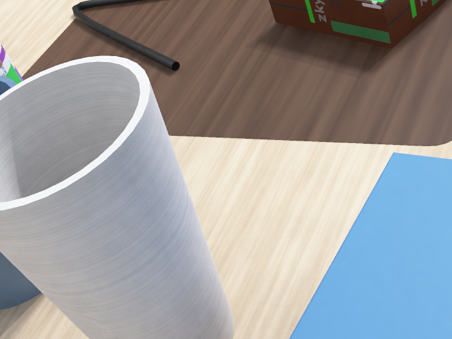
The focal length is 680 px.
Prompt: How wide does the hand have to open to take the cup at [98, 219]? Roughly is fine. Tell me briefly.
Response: 6 cm, roughly.

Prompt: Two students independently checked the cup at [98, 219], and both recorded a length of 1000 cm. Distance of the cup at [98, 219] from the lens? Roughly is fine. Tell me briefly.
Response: The depth is 18 cm.

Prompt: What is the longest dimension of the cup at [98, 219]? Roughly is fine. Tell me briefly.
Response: It looks closer to 12 cm, so I'd double-check that 1000 cm.

